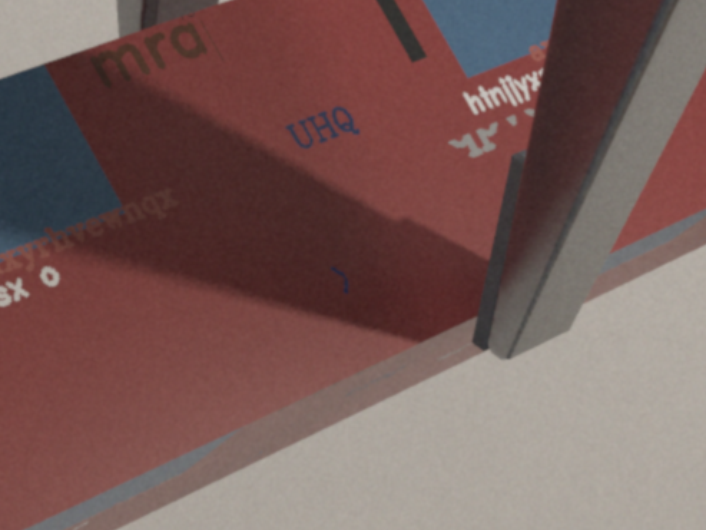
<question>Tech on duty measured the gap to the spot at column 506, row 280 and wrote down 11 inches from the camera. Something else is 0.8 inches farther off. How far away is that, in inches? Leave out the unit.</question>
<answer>11.8</answer>
